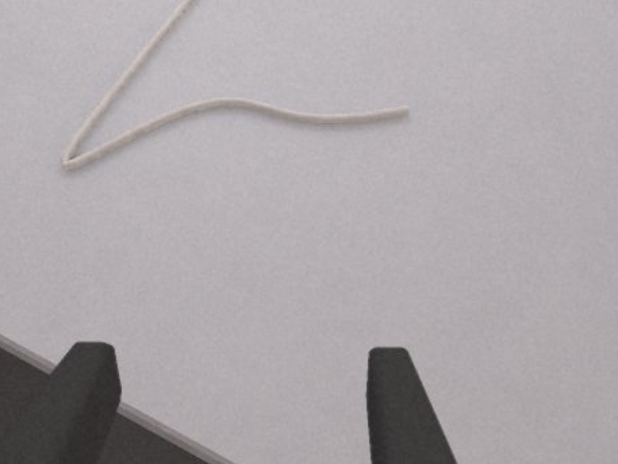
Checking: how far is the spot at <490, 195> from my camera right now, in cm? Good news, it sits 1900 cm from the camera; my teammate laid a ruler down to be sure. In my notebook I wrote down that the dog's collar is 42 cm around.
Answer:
About 31.2 cm, going by the photo. Is 1900 cm a typo?
